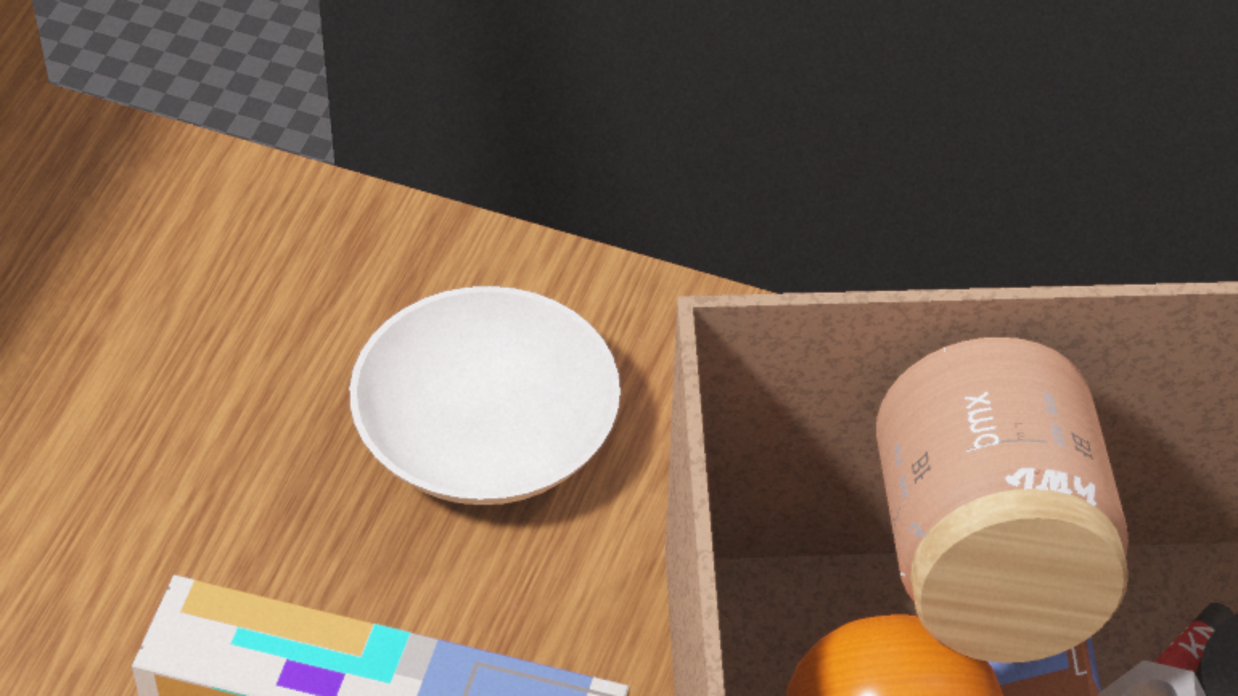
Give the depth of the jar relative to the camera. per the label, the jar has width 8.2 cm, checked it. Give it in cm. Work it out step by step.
Real size = 8.2 cm (your figure)
Edge pixels: (891, 519), (1112, 480)
Size in the image = √((1112 - 891)² + (519 - 480)²) = 224 px
Focal length ≈ 2790 px
Distance from the camera = focal length · real size / size in the image = 2790 · 8.2 / 224 = 102.1 cm
